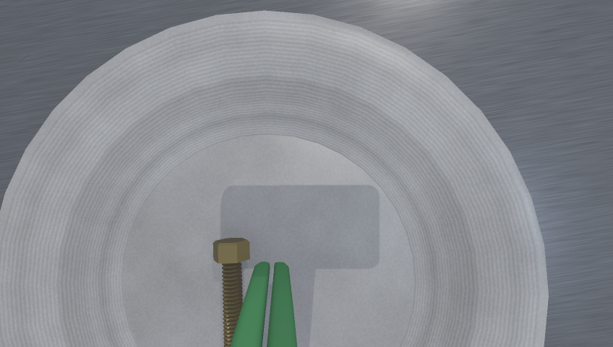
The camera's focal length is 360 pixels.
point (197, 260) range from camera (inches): 5.8
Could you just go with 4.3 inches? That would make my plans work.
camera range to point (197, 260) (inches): 5.8
